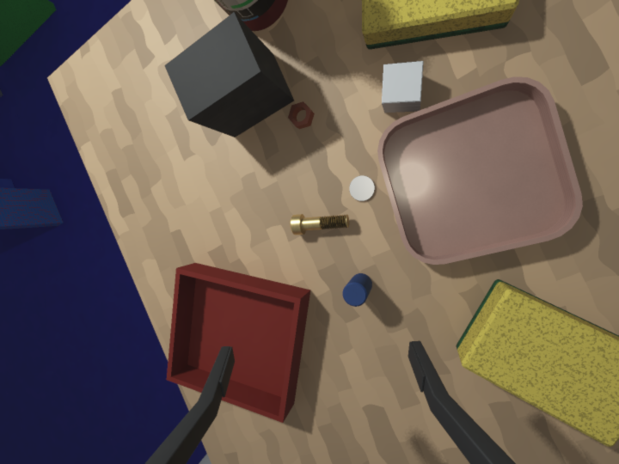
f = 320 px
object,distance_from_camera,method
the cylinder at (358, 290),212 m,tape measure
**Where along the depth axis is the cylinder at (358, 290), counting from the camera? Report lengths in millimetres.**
Roughly 212 mm. The 212 m figure must have the wrong number or unit.

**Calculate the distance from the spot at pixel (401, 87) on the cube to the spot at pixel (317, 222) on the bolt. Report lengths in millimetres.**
Estimated: 104 mm.

